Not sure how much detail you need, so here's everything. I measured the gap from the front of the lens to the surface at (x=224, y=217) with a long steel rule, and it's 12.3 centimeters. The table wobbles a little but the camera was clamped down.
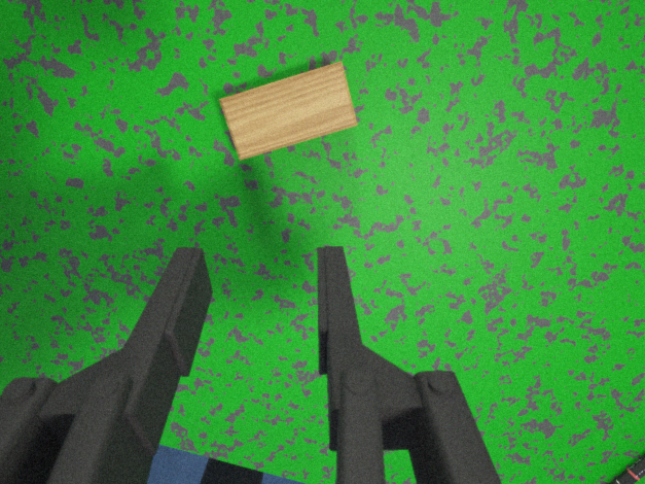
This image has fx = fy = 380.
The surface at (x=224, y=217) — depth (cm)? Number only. 12.3
